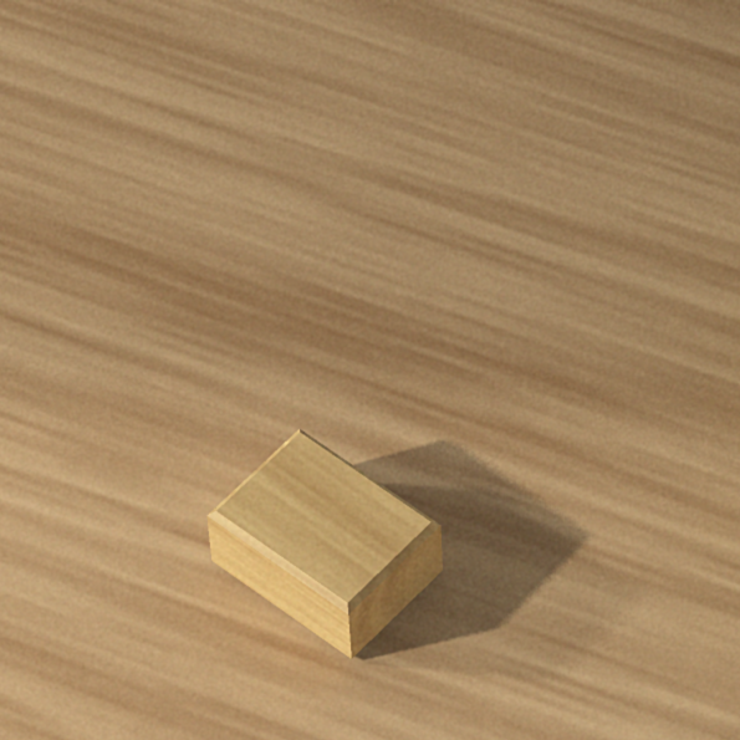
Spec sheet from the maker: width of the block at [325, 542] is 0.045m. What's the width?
0.045m

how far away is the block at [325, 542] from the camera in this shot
1.073m

